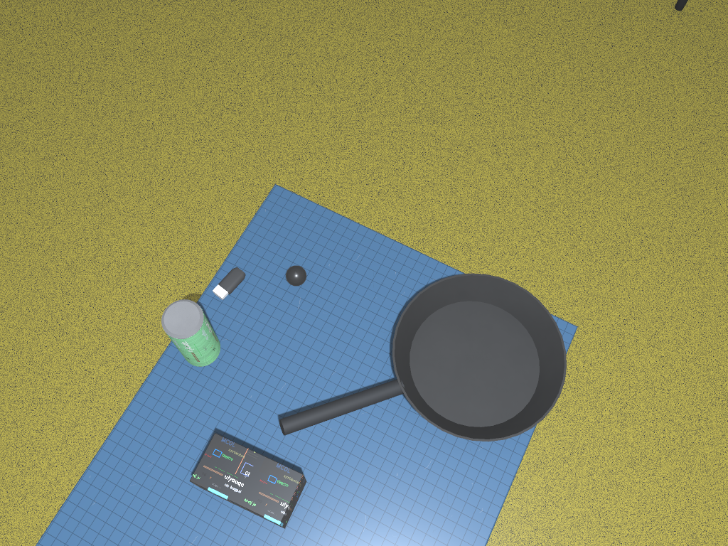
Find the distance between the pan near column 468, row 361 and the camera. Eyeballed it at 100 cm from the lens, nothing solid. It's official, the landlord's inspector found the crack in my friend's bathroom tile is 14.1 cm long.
Approximately 100.3 cm.
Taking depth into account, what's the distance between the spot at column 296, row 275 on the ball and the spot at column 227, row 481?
Approximately 30.7 cm.
